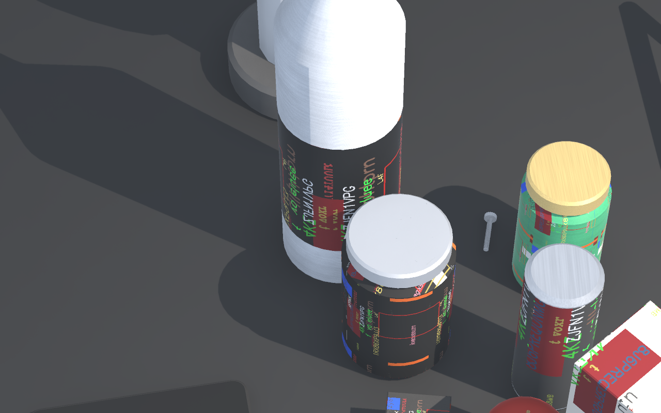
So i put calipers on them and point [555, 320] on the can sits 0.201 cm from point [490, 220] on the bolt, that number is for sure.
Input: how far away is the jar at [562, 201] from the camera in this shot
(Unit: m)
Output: 1.271m
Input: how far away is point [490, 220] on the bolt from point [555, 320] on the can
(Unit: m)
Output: Roughly 0.201m. The 0.201 cm figure must have the wrong number or unit.
